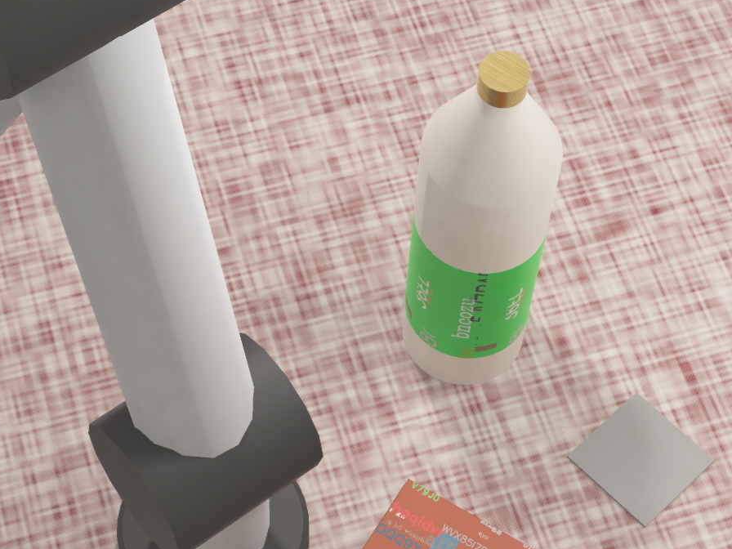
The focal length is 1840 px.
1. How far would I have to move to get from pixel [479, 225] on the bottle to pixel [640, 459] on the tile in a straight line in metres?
About 0.253 m
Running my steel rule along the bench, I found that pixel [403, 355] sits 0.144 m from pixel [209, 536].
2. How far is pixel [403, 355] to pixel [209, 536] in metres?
0.144 m
